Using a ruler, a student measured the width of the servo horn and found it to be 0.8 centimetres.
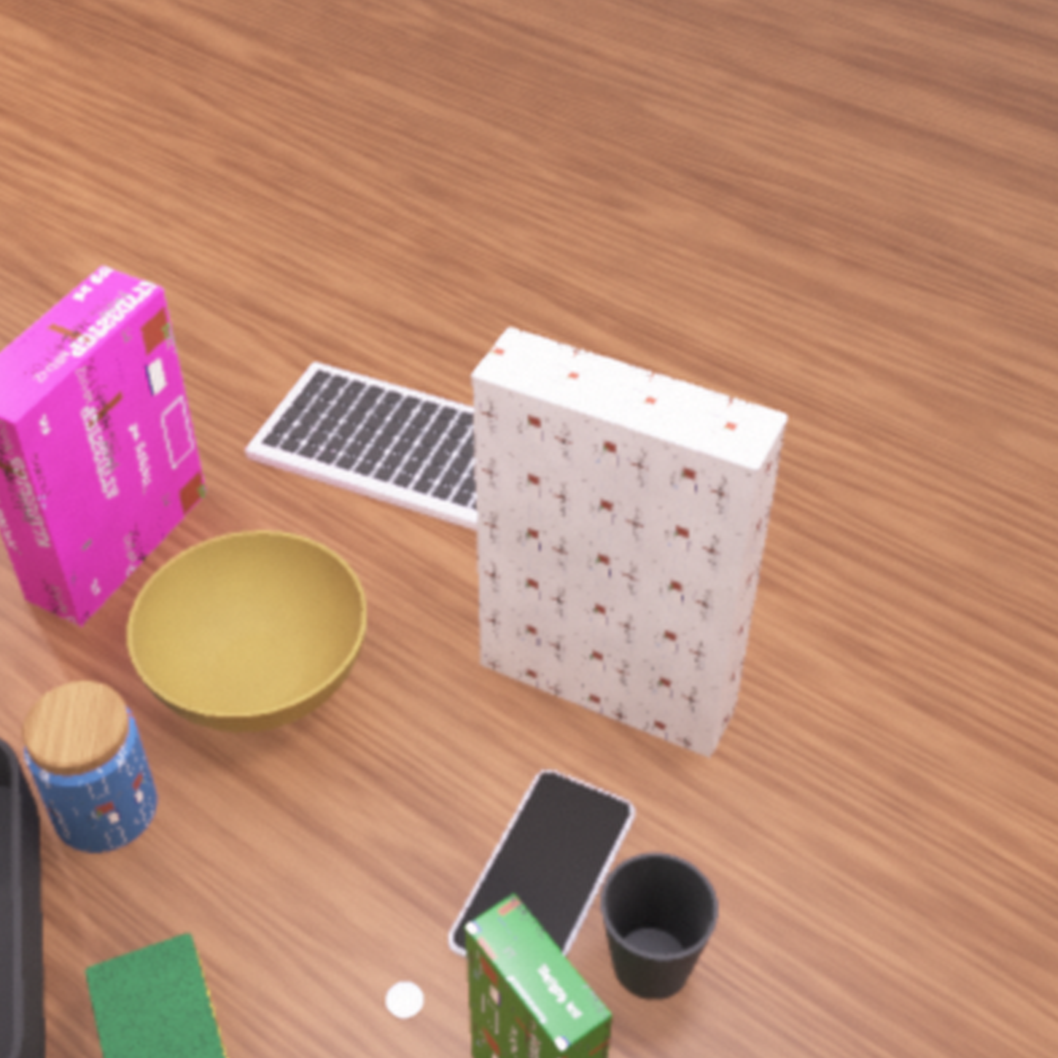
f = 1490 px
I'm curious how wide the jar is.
7.3 centimetres or so.
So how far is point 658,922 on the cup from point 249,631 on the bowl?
My estimate is 40.6 centimetres.
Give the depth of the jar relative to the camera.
Roughly 100.7 centimetres from the viewpoint.
